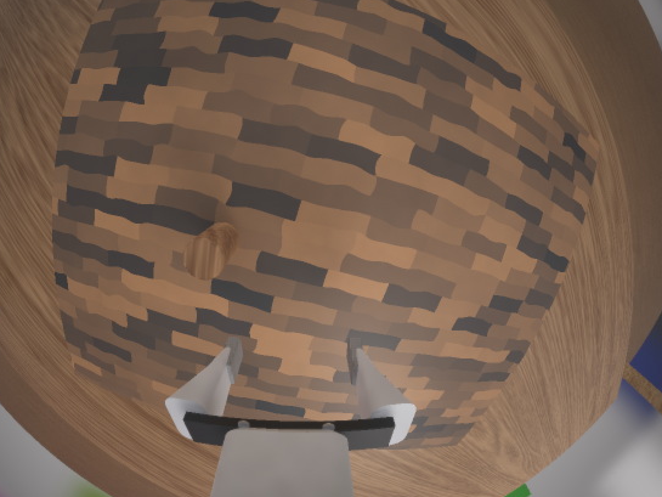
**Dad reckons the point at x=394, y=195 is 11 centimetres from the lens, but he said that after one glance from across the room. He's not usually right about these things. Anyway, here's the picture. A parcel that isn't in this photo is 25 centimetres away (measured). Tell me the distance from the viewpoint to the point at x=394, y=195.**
18 centimetres

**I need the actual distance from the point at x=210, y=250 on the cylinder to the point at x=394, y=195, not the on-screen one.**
12 centimetres

